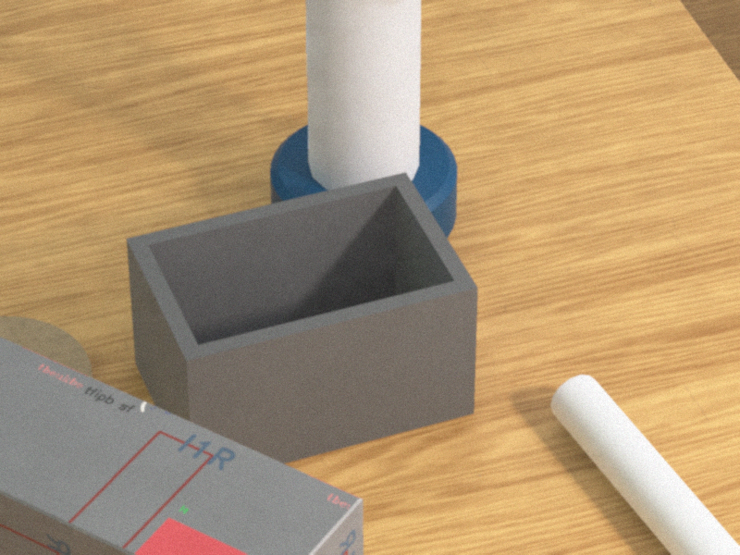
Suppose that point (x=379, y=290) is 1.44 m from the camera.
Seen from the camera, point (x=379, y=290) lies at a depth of 1.44 m.
